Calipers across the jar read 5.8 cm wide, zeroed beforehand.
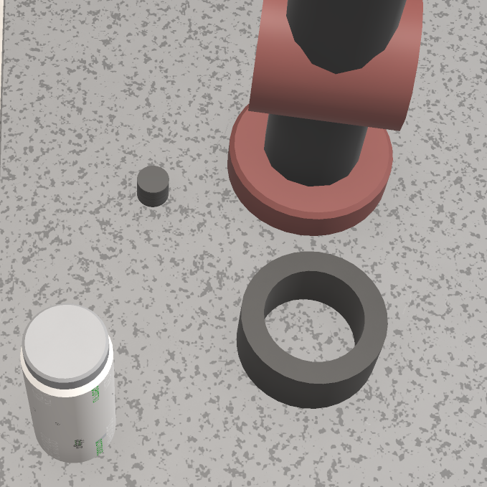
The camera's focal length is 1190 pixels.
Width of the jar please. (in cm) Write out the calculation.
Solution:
True span ≈ 5.8 cm, as given
No estimate is needed, so the answer is 5.8 cm.
